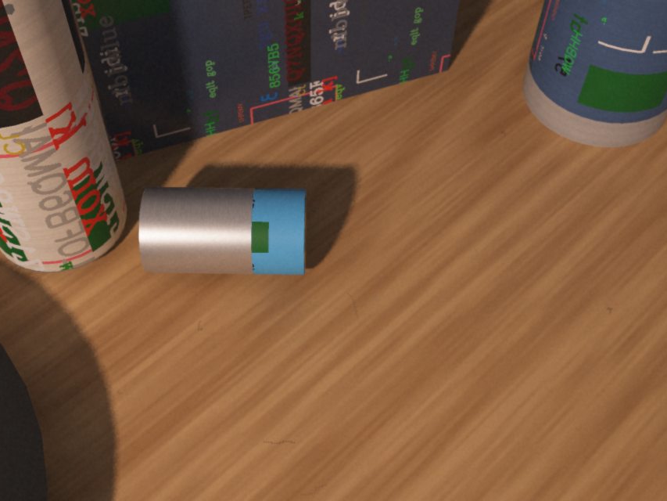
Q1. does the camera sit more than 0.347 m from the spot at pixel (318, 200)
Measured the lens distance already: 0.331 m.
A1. No

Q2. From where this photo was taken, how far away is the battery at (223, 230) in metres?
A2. 0.286

